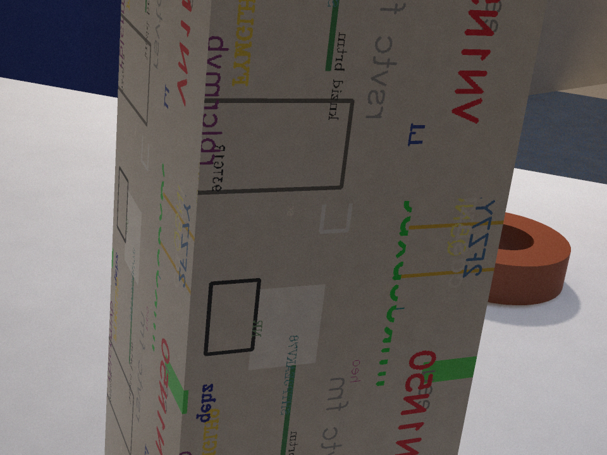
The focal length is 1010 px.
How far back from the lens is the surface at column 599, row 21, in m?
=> 4.811
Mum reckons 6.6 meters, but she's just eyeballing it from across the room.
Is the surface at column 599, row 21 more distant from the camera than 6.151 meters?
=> No.
